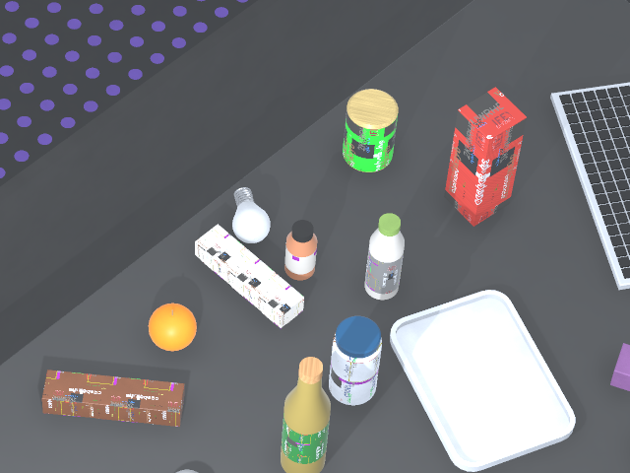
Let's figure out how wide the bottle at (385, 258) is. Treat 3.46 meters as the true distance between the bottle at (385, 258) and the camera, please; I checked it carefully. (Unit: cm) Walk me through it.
Depth ≈ 346.0 cm (your figure)
Endpoints: (369, 254), (402, 258)
Size in pixels = √((402 - 369)² + (258 - 254)²) = 33 px
Focal length ≈ 2320 px
Actual size = depth · size in pixels / focal length = 346.0 · 33 / 2320 = 4.9 cm
